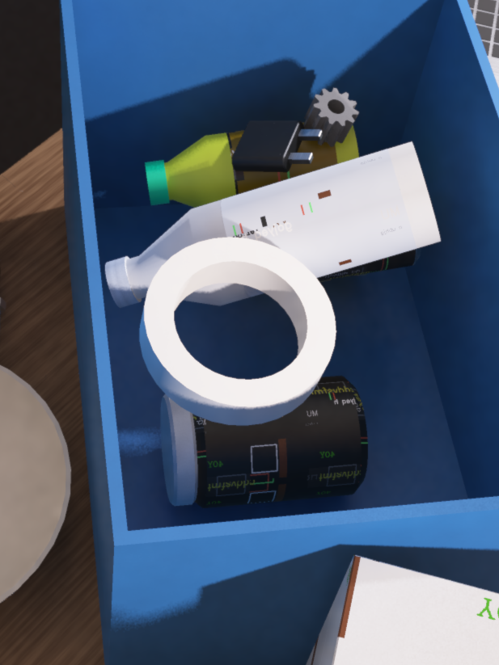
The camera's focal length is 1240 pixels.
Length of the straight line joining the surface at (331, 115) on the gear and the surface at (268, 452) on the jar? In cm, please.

About 22.5 centimeters

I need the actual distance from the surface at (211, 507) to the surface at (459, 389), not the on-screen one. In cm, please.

About 19 centimeters

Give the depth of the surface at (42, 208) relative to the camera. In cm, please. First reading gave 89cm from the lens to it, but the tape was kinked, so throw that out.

About 94.5 centimeters

